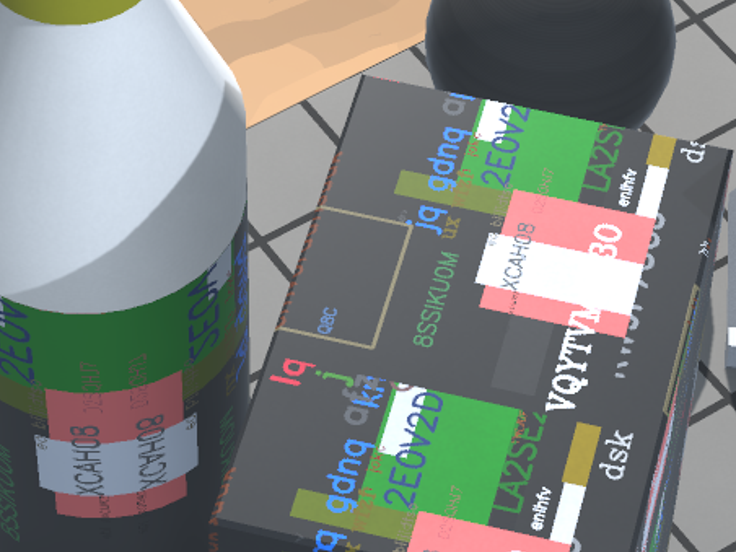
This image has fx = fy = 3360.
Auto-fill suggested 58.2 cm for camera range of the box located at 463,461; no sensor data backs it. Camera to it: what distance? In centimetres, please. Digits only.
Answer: 49.9
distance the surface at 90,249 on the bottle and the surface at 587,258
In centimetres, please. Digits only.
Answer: 9
